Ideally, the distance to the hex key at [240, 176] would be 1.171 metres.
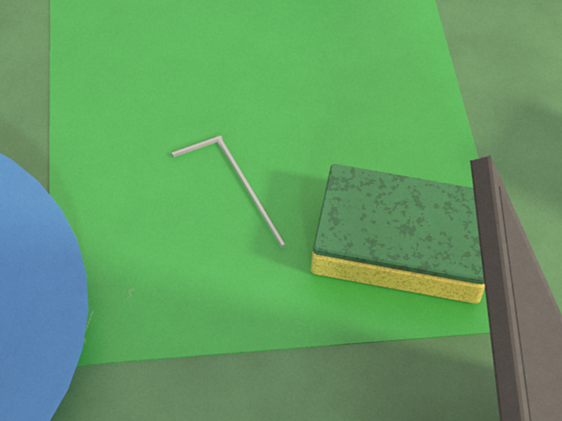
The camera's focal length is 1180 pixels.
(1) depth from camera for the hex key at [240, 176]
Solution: ~0.66 metres
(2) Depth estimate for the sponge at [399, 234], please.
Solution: ~0.613 metres
